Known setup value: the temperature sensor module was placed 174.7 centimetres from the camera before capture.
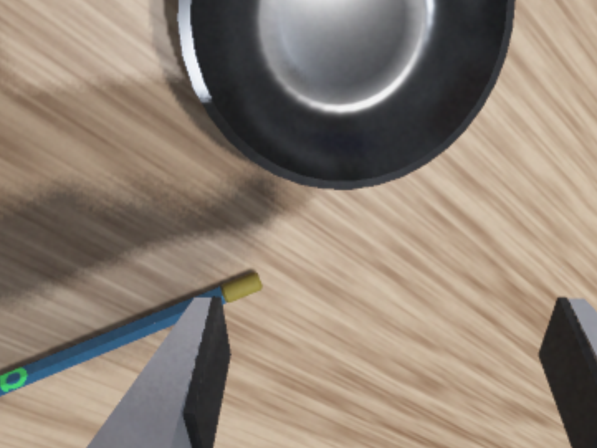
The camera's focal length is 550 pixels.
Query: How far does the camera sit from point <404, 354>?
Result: 24 centimetres
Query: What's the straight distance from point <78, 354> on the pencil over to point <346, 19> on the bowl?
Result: 14 centimetres
